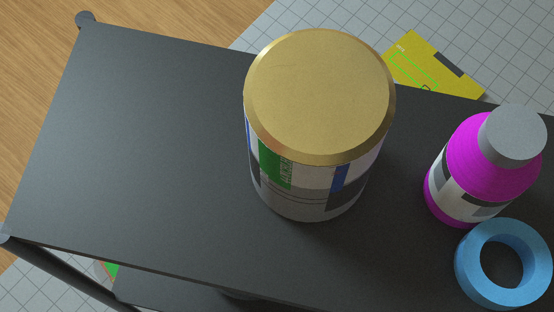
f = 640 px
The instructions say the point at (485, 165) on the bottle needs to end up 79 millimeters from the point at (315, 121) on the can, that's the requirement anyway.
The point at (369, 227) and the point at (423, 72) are 705 millimeters apart.
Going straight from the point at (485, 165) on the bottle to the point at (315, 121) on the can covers 93 millimeters.
